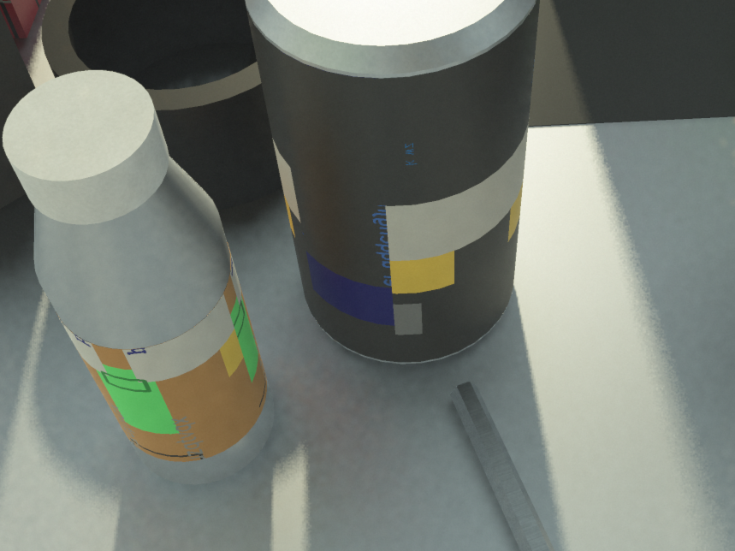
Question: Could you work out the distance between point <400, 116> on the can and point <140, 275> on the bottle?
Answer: ~64 mm

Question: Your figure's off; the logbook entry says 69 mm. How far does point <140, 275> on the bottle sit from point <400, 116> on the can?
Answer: That's given as 69 mm.

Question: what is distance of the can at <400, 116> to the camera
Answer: Depth: 231 mm.

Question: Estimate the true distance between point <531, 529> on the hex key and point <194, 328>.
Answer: 112 mm

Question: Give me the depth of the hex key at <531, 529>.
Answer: That's 282 mm.

